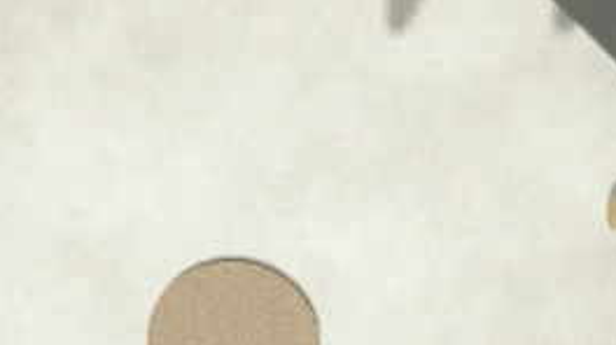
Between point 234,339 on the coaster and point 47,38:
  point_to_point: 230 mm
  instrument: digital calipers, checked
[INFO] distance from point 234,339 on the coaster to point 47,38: 230 mm
